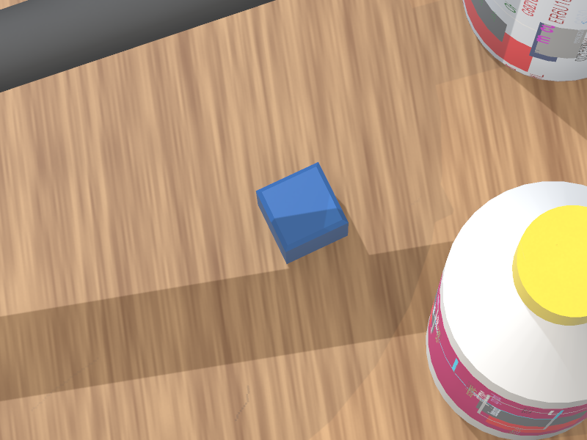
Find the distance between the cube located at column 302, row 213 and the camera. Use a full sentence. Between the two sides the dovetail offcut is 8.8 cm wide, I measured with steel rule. The camera is separated from the cube located at column 302, row 213 by 63.3 cm.
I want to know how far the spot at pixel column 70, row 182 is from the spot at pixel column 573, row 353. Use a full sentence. The vector from the spot at pixel column 70, row 182 to the spot at pixel column 573, row 353 has a length of 20.5 cm.
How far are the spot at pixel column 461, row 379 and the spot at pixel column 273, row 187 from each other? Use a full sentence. From the spot at pixel column 461, row 379 to the spot at pixel column 273, row 187 it is 9.7 cm.
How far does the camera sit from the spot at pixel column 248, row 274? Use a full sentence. Along the camera's viewing axis, the spot at pixel column 248, row 274 is 65.2 cm out.
